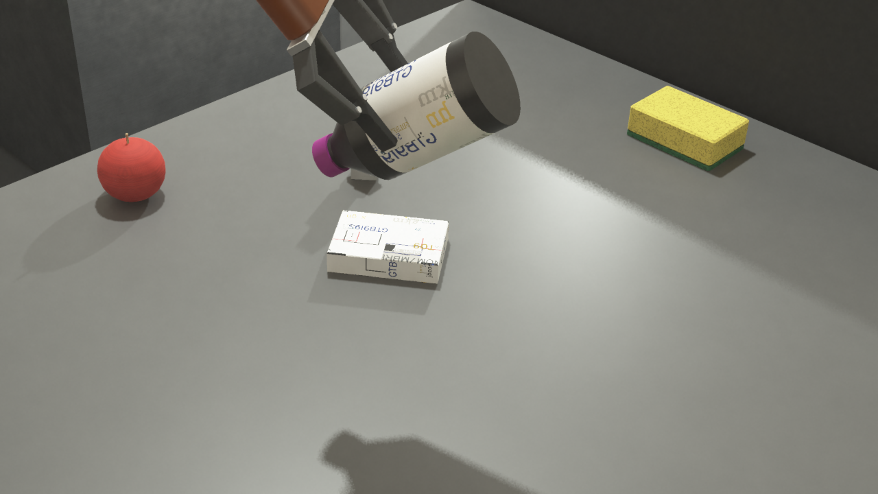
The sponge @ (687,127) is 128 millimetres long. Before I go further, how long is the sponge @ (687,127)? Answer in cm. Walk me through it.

Real span = 12.8 cm (as stated)
Answer: 12.8 cm
